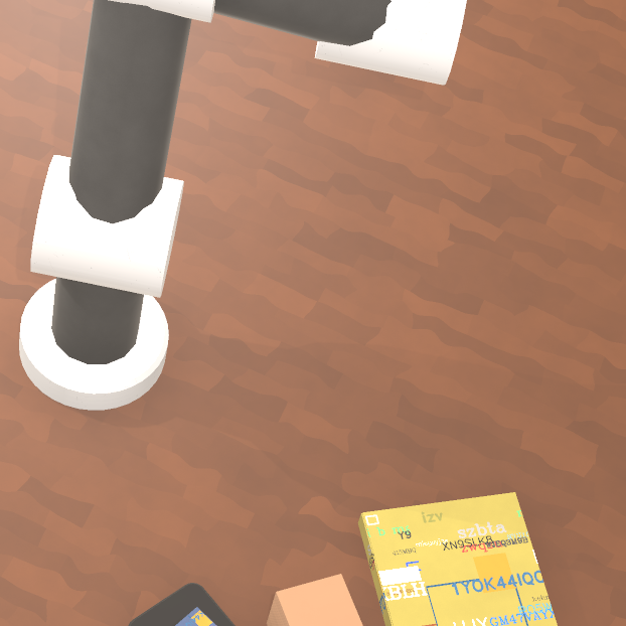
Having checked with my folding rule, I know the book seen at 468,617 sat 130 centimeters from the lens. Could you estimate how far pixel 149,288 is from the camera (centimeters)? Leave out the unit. 126
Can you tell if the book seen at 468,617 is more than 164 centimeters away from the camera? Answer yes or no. no
